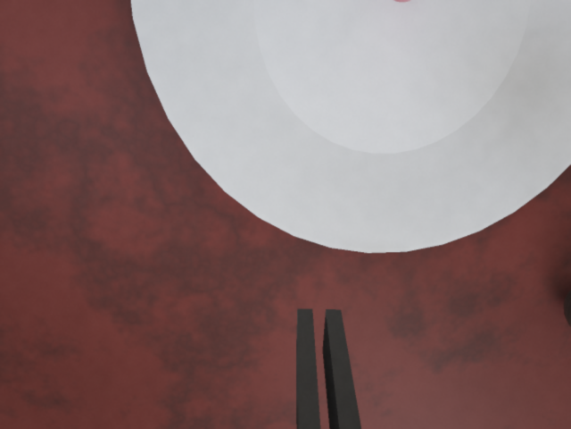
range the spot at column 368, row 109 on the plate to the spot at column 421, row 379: 19 cm
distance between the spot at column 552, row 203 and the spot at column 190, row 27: 23 cm
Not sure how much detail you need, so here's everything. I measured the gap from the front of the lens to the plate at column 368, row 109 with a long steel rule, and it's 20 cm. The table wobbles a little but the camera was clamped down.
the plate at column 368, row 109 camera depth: 20 cm
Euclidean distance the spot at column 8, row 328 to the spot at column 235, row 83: 21 cm
